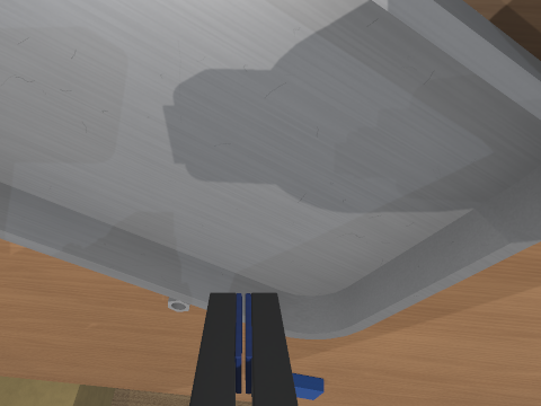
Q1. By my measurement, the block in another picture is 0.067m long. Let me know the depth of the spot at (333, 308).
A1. 0.23m

